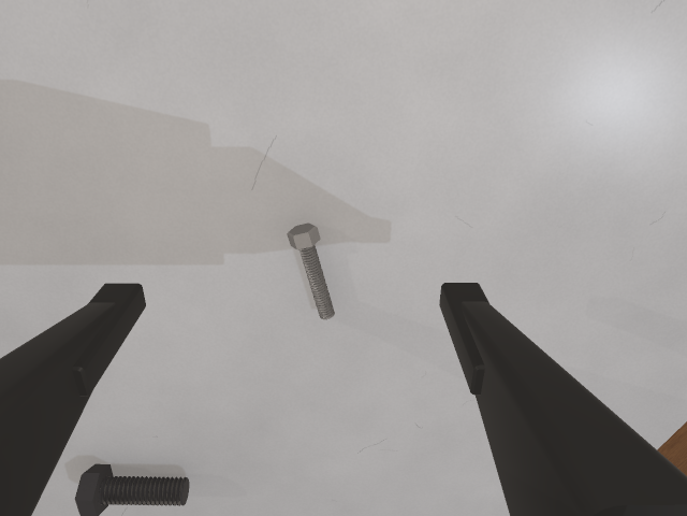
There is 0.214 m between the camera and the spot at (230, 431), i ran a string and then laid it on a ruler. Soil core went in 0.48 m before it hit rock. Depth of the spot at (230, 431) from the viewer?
0.214 m
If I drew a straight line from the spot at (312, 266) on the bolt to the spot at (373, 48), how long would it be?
0.071 m
